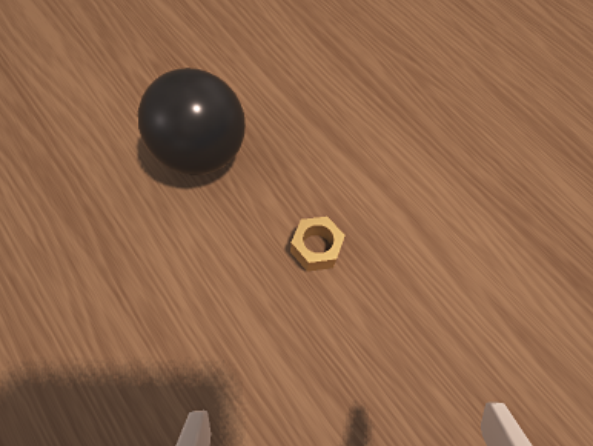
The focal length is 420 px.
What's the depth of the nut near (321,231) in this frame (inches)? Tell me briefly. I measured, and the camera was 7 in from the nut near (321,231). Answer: Using the given value, 7 in.
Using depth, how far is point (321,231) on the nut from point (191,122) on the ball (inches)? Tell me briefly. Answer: Straight line: 3 in.
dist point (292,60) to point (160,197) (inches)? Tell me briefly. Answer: Straight line: 4 in.
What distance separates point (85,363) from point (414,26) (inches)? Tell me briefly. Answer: Straight line: 9 in.
